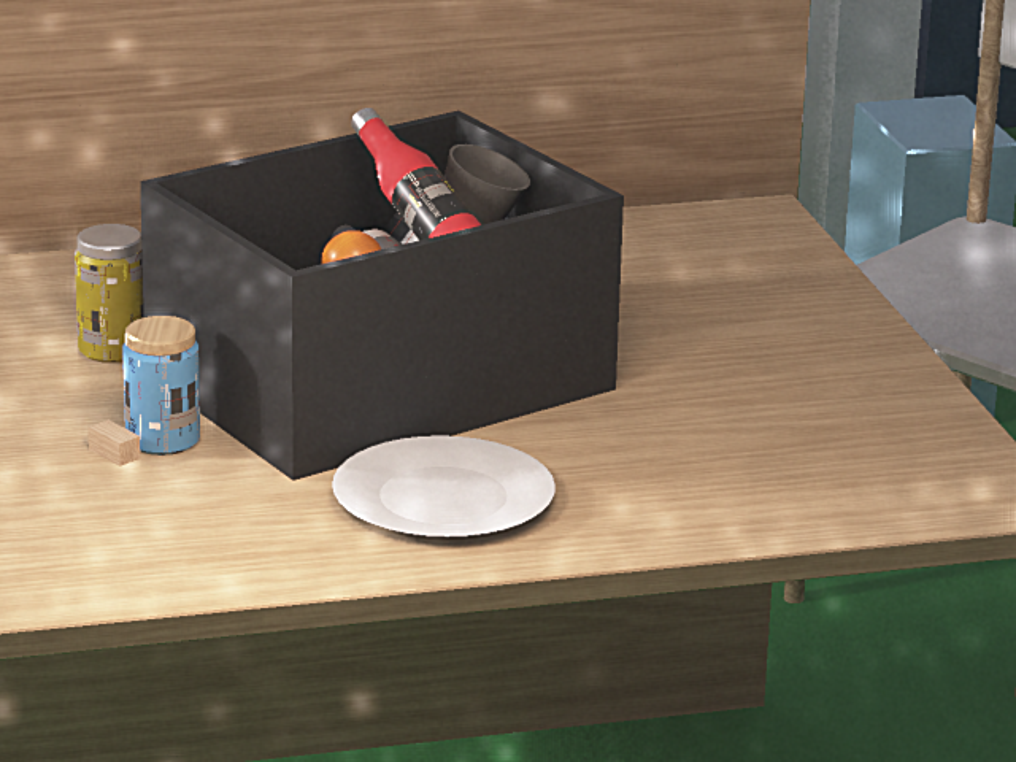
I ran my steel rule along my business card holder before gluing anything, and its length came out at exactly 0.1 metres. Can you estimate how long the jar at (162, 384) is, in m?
~0.14 metres
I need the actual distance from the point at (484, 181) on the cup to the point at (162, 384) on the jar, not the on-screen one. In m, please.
~0.42 metres
